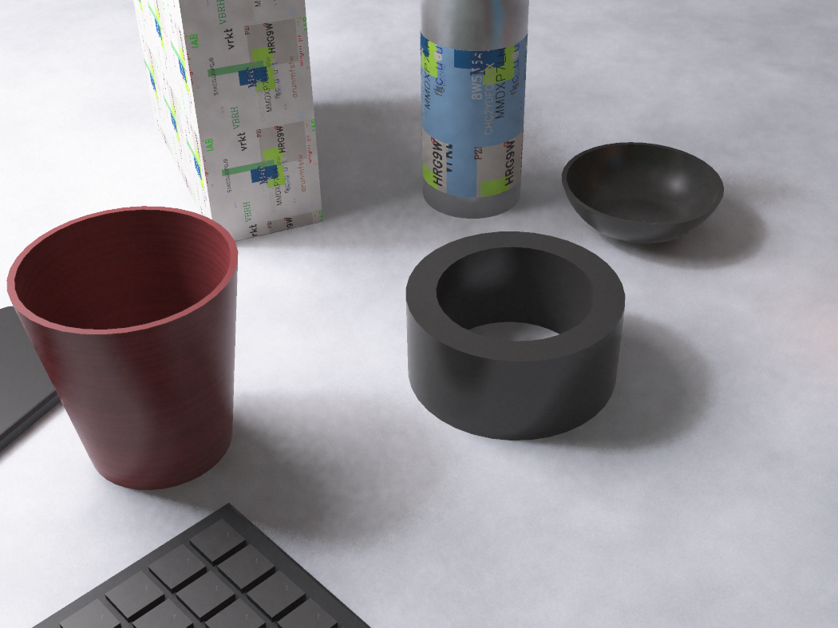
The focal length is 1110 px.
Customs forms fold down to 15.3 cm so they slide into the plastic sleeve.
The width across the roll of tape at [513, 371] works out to 10 cm.
